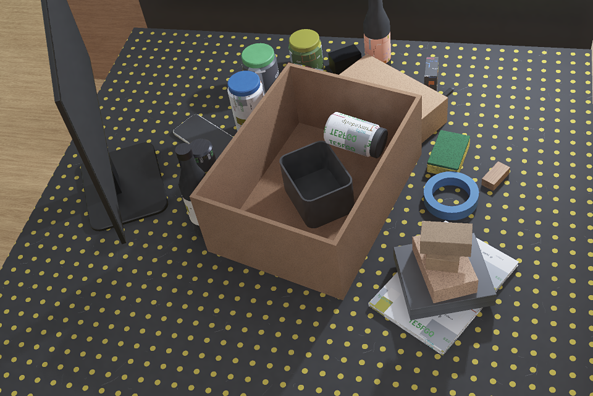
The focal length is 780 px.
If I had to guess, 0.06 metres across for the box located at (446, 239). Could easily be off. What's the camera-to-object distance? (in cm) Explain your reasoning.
Physical span ≈ 5.6 cm
Edge pixels: (445, 255), (447, 222)
Span in pixels = √((447 − 445)² + (255 − 222)²) = 33 px
Depth = focal length × physical span ÷ span in pixels = 780 × 5.6 ÷ 33 = 132.4 cm
